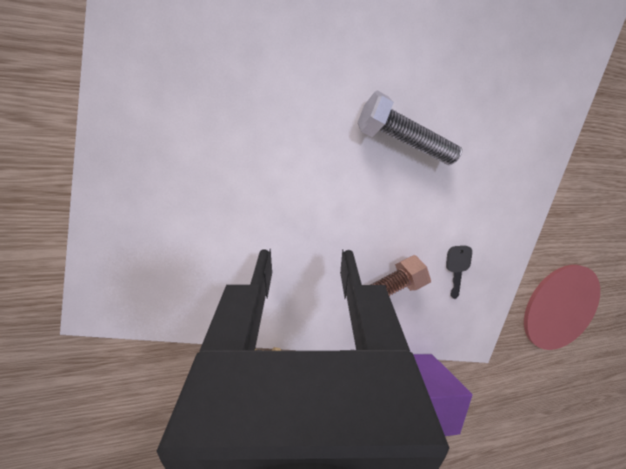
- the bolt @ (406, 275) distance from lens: 21 cm
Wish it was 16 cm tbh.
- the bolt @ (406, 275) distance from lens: 21 cm
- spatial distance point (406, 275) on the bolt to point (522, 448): 33 cm
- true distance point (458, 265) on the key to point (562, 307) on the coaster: 15 cm
